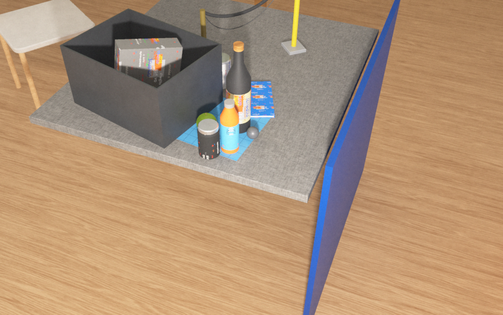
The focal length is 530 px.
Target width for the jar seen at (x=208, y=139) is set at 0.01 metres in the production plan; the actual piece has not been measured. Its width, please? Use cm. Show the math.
Distance ≈ 155.6 cm
Edges: (197, 139), (219, 138)
Size in the image = √((219 − 197)² + (139 − 138)²) = 22 px
Physical size = distance × size in the image / focal length = 155.6 × 22 / 530 = 6.5 cm
